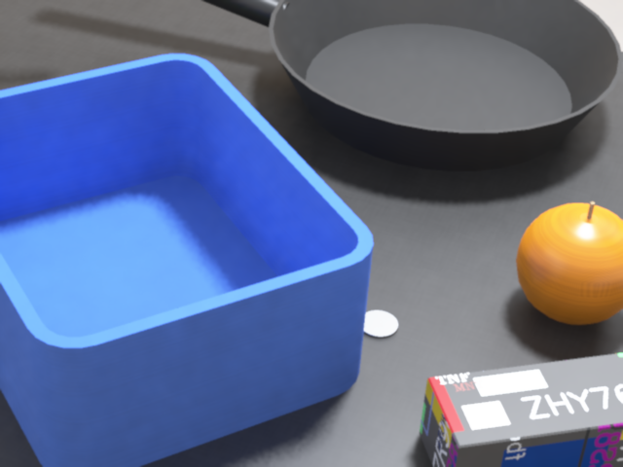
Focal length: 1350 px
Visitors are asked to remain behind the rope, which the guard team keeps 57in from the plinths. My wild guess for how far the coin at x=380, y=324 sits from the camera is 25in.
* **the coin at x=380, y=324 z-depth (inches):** 29
